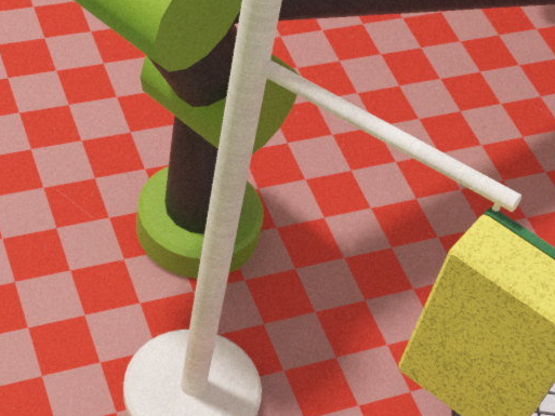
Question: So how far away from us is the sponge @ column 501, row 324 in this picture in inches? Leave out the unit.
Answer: 22.1

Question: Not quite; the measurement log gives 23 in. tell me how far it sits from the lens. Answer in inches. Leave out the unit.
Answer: 23

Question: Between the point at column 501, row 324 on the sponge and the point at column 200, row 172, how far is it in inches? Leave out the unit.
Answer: 15.3

